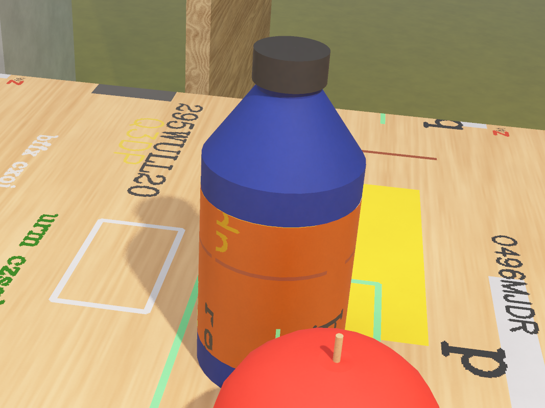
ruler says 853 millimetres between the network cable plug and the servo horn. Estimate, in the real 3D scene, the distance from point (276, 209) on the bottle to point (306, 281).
36 millimetres

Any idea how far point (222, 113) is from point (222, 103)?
20 millimetres

